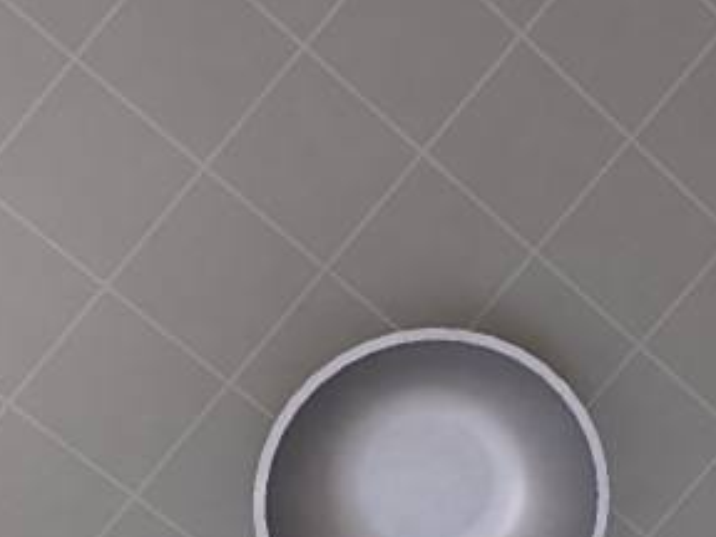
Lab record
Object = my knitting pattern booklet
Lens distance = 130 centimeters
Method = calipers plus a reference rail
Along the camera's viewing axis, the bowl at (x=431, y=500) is 27.4 centimeters out.
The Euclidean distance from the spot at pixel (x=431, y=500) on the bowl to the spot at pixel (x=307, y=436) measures 4.6 centimeters.
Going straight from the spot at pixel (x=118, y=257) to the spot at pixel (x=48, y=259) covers 1.9 centimeters.
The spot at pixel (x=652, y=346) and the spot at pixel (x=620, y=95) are 7.7 centimeters apart.
